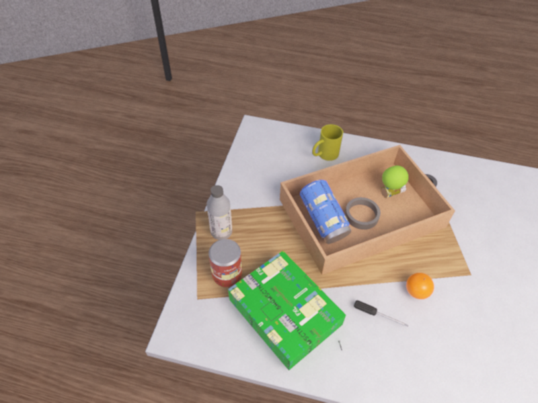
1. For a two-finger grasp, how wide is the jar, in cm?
7.4
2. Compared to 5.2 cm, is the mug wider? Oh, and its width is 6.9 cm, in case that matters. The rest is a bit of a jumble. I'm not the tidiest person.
yep
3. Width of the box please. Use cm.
22.3
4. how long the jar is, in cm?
16.1
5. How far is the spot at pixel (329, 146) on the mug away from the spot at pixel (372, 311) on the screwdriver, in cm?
50.4
